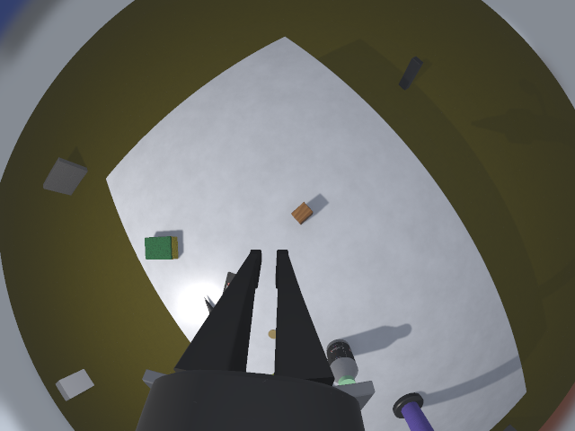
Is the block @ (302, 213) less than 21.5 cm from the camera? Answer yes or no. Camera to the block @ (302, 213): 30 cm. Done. No
